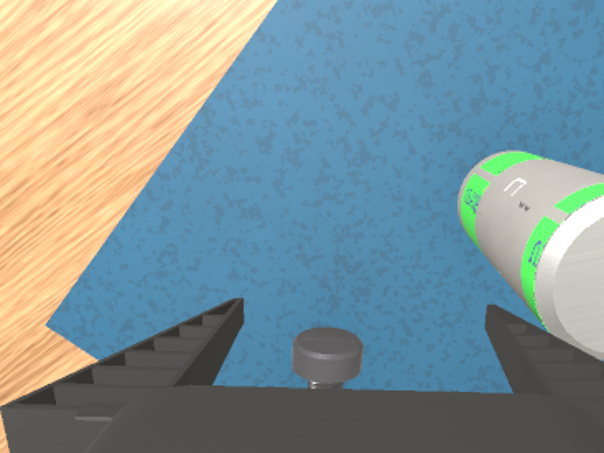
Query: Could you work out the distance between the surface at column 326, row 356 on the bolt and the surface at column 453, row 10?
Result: 0.178 m
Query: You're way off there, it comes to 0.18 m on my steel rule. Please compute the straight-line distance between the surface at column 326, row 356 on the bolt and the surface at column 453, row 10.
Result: 0.18 m
